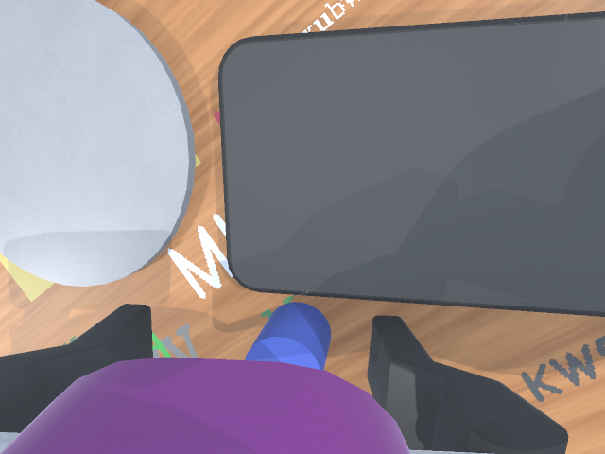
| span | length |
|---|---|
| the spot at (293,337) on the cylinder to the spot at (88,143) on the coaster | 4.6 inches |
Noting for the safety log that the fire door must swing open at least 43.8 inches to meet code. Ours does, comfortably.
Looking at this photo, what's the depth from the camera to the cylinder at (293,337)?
Depth: 4.9 inches.
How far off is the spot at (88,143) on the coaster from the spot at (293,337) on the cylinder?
4.6 inches, as you mentioned.
